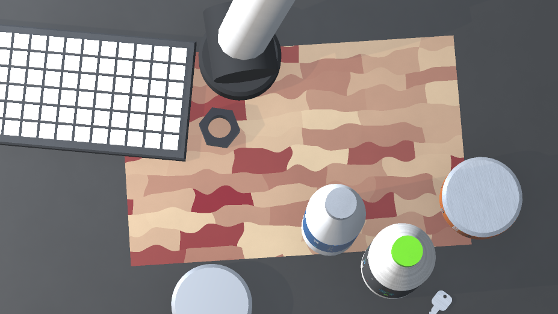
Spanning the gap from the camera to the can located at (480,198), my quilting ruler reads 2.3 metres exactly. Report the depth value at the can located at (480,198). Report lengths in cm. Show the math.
Depth = 230.0 cm (as stated)
There's nothing to calculate: the depth is 230.0 cm.
